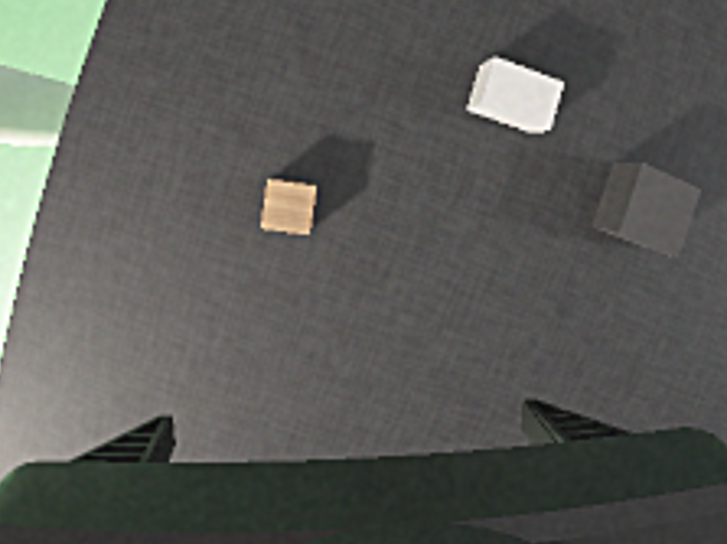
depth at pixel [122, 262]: 479 mm.
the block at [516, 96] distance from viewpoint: 434 mm.
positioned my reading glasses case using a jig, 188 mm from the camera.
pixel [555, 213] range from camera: 492 mm.
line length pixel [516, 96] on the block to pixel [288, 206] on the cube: 166 mm.
